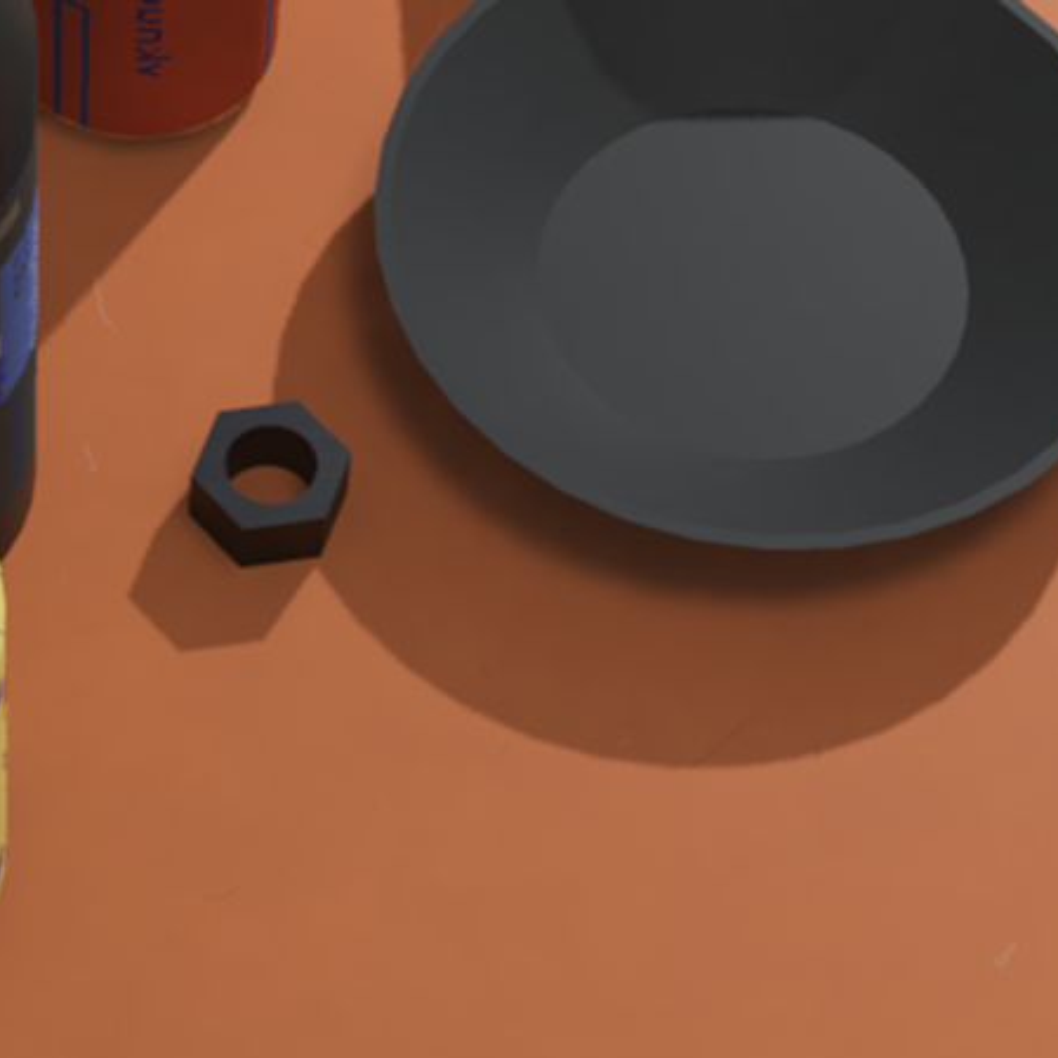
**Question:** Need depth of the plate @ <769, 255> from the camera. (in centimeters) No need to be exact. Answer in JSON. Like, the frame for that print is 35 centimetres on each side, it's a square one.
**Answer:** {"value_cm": 91}

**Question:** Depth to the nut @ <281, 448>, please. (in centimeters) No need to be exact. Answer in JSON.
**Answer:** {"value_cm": 89}

